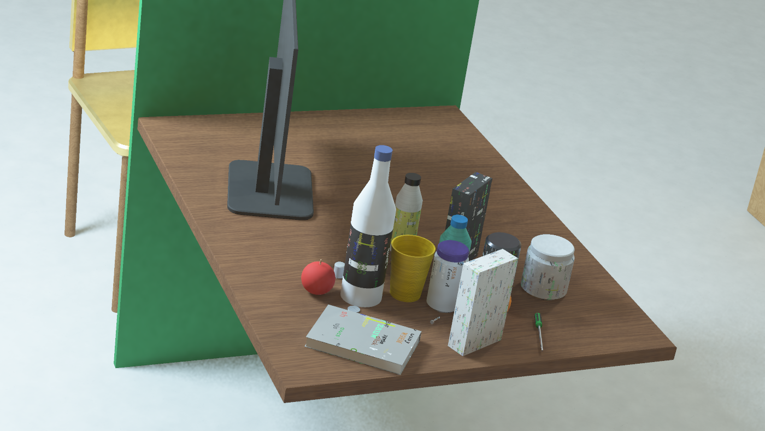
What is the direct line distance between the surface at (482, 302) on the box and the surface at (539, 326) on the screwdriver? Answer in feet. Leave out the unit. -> 0.6
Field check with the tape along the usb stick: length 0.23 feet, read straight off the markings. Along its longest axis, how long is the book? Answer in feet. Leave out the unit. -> 0.6
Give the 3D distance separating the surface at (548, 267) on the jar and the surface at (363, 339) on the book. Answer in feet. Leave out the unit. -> 1.4
